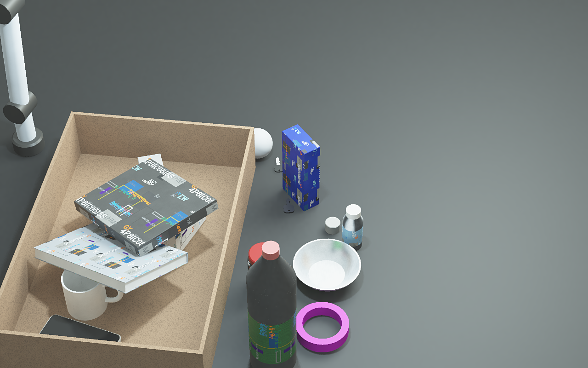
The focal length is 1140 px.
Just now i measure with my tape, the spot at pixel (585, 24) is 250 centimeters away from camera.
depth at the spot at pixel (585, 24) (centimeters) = 250
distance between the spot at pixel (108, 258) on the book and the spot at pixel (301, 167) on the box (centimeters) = 38
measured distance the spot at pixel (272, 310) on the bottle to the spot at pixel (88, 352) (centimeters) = 30
